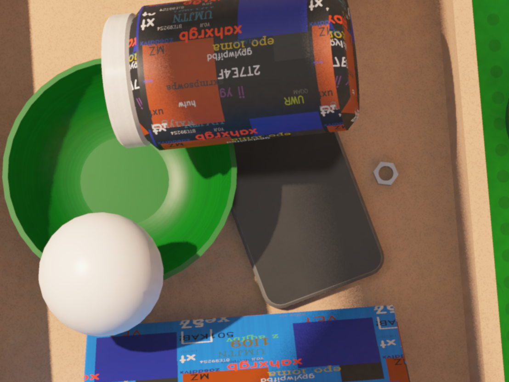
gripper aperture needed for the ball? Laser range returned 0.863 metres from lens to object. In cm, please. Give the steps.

Depth = 86.3 cm (as stated)
Edges: (42, 254), (159, 293)
Size in the image = sqrt((159 - 42)**2 + (293 - 254)**2) = 123 px
Focal length ~ 1940 px
Physical size = depth * size in the image / focal length = 86.3 * 123 / 1940 = 5.5 cm
